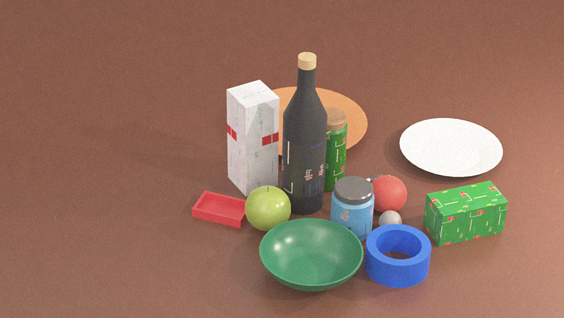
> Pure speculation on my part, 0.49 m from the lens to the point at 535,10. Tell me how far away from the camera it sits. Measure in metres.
2.55
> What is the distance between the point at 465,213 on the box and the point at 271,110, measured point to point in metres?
0.38
